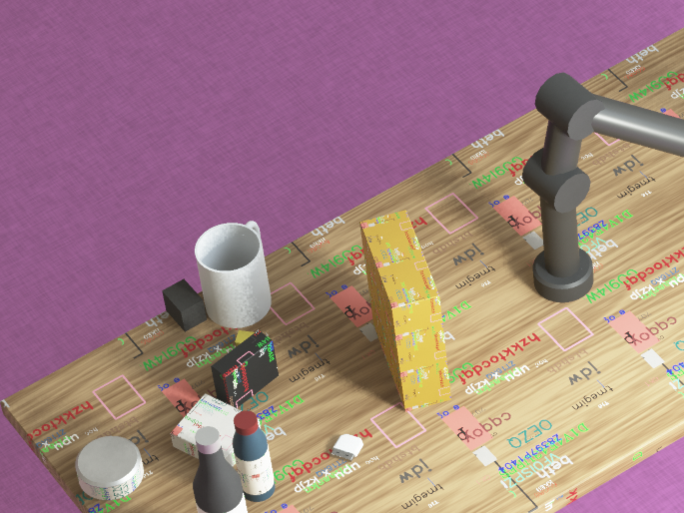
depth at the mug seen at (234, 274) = 14.7 feet
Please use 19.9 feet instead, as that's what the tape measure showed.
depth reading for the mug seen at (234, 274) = 19.9 feet
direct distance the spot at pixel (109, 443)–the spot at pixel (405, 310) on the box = 1.9 feet
